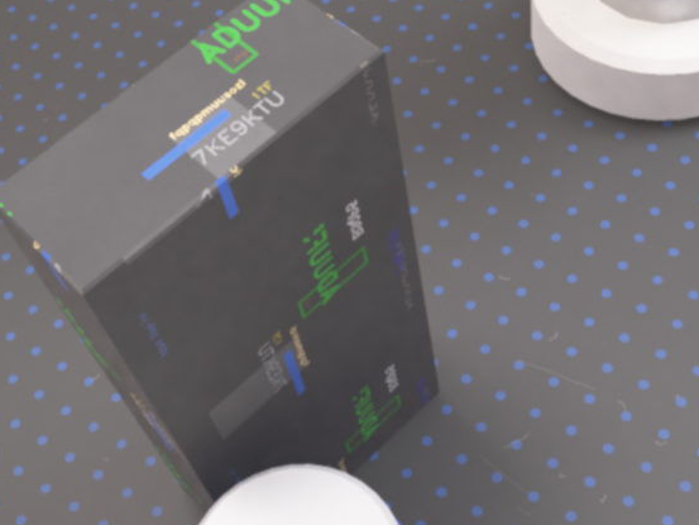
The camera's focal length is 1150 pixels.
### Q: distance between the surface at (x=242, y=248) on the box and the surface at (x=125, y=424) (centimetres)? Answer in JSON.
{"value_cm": 17.3}

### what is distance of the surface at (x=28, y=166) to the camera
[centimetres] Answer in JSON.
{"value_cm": 26.3}

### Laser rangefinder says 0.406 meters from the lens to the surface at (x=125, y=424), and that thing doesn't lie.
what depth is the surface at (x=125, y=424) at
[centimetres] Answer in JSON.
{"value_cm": 40.6}

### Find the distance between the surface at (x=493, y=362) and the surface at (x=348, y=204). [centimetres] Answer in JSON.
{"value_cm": 13.6}

